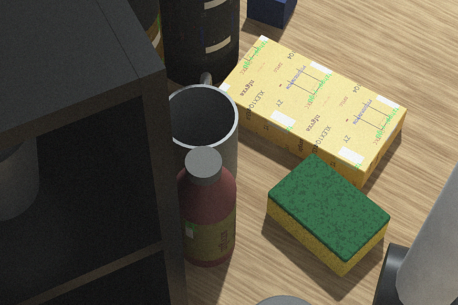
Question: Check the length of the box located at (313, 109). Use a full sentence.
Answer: The true length of the box located at (313, 109), not its pixel size, is 6.8 in.

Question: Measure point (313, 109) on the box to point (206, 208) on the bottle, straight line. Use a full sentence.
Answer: The straight-line distance between point (313, 109) on the box and point (206, 208) on the bottle is 7.7 in.

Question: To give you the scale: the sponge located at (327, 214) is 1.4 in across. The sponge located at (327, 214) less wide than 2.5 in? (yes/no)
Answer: Yes

